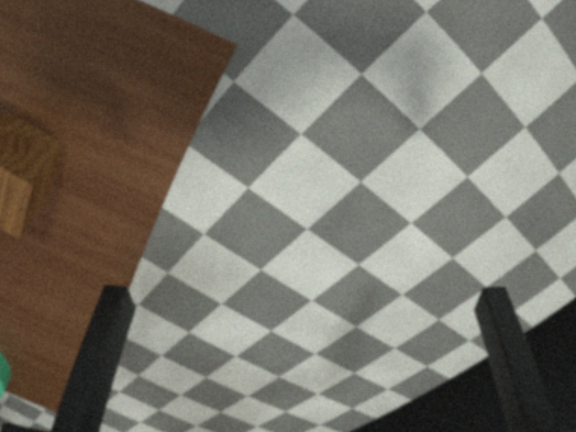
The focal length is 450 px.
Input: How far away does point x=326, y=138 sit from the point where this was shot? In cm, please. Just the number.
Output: 18
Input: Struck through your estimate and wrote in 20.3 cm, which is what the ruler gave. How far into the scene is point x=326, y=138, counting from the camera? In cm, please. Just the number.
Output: 20.3
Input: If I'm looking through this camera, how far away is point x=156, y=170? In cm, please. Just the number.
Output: 21.2
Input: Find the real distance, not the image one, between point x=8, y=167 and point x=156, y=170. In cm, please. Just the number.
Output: 7.2
